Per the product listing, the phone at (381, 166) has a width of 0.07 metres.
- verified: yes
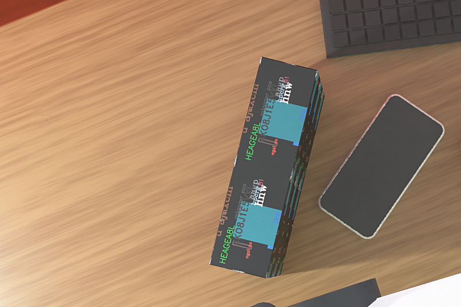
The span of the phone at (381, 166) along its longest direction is 0.15 metres.
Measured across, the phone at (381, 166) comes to 0.07 metres.
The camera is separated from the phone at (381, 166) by 1.91 metres.
